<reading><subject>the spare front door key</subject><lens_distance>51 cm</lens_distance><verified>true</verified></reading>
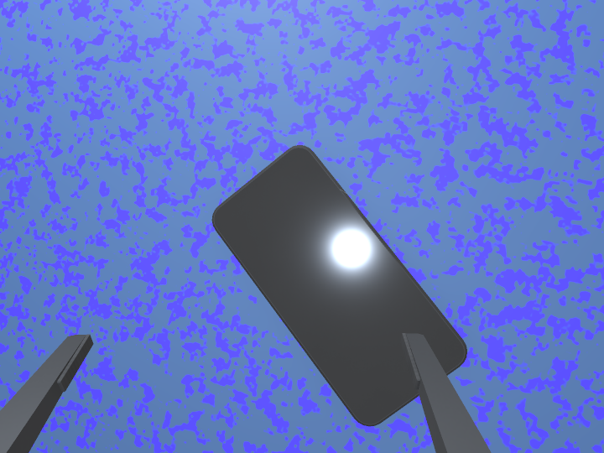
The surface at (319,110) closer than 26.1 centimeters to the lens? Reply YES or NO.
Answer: YES
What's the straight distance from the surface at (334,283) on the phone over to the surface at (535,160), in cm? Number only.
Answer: 12.7
